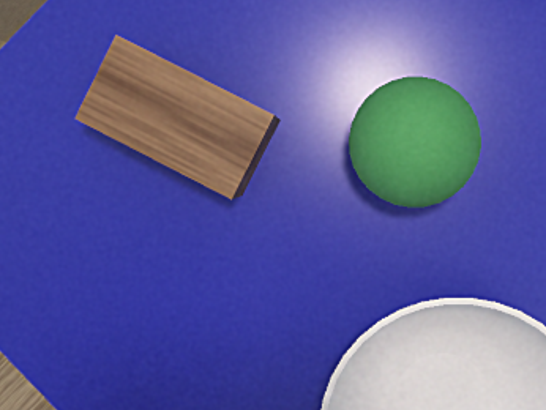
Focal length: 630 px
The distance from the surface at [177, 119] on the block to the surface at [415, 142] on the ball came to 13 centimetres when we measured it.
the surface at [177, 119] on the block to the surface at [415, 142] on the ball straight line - 13 centimetres.
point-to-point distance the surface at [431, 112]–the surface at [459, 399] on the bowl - 17.8 centimetres.
